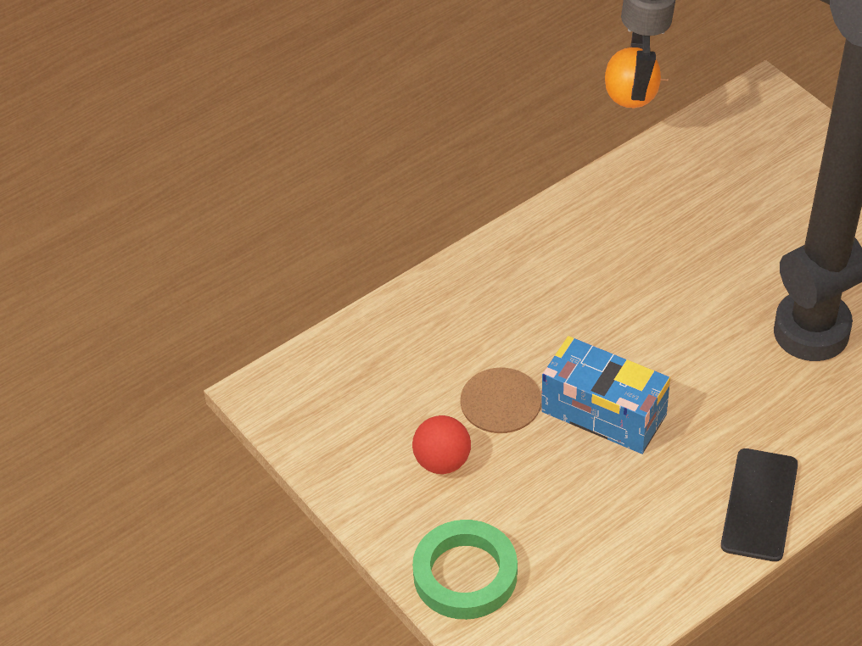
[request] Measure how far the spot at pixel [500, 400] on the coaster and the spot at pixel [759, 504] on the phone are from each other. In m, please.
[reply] Around 0.33 metres.
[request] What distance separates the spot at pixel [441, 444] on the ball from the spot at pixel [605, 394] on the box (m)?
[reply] Around 0.19 metres.
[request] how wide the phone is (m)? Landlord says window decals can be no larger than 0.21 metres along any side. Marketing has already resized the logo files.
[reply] Around 0.07 metres.
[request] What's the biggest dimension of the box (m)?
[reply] Around 0.15 metres.
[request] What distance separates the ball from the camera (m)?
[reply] Around 2.11 metres.
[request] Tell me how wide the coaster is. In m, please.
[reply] Around 0.09 metres.
